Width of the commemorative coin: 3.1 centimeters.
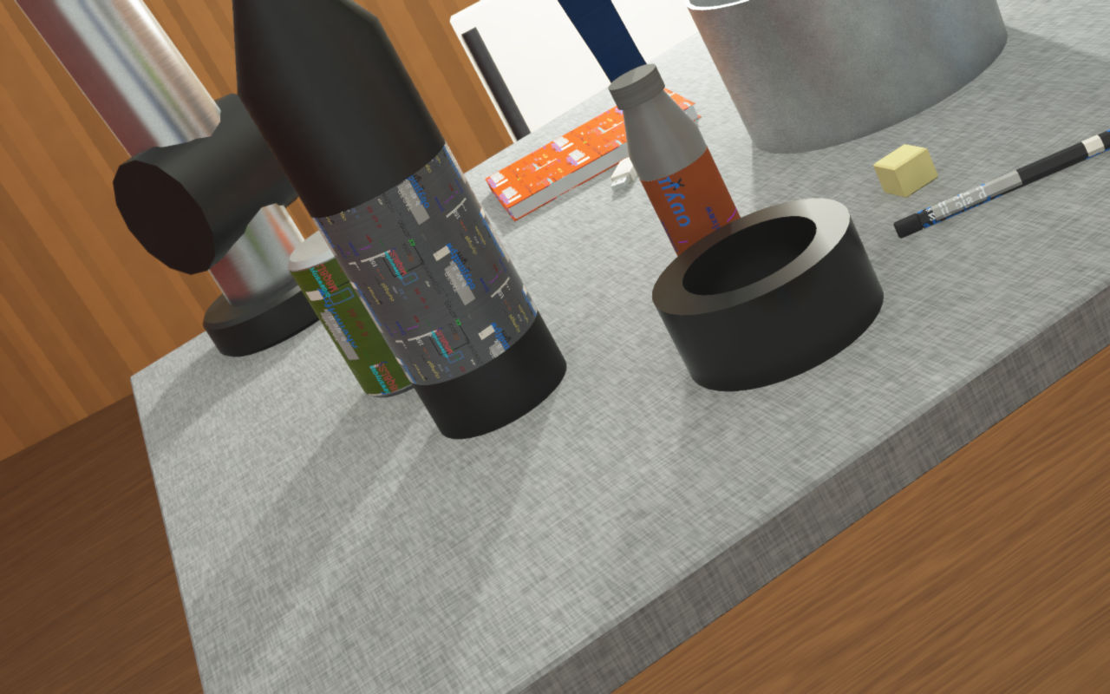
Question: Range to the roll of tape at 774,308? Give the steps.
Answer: Real size ≈ 10.7 cm
Endpoints: (675, 343), (864, 249)
Size in pixels = √((864 − 675)² + (343 − 249)²) = 211 px
Focal length ≈ 1400 px
Distance = focal length × real size / size in pixels = 1400 × 10.7 / 211 = 71.0 cm
